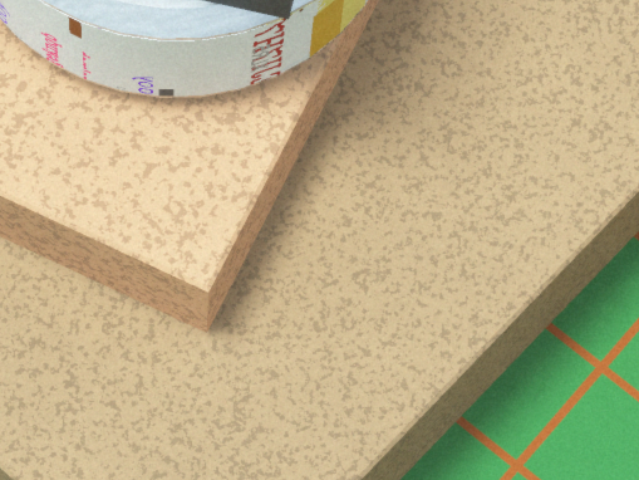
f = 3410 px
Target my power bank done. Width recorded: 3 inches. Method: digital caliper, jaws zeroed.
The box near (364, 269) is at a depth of 26 inches.
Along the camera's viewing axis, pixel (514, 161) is 26 inches out.
